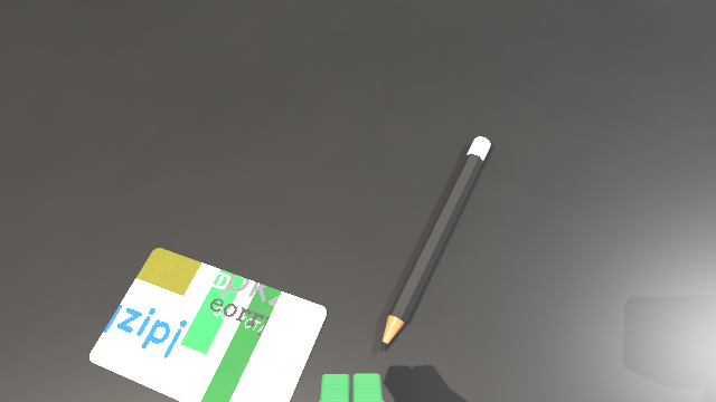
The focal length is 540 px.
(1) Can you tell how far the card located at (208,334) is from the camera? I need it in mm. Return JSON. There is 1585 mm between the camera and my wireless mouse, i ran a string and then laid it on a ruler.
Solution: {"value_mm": 222}
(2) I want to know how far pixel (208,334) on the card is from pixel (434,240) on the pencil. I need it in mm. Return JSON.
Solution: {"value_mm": 101}
